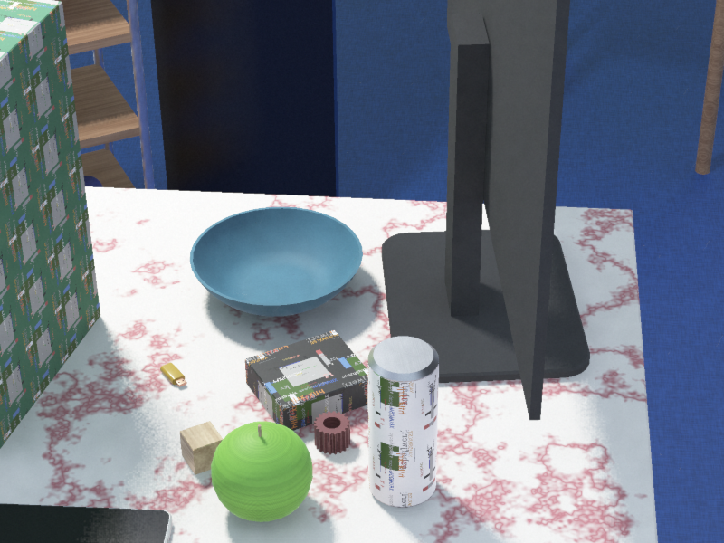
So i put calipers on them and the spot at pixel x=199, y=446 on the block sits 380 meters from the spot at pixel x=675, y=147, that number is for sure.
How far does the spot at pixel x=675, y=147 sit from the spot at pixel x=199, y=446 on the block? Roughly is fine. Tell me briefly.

About 2.1 meters, going by the photo. Is 380 meters a typo?

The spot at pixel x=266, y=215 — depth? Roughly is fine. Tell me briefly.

About 1.6 meters.

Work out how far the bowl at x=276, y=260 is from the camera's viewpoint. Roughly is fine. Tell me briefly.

Estimated at 1.6 meters.

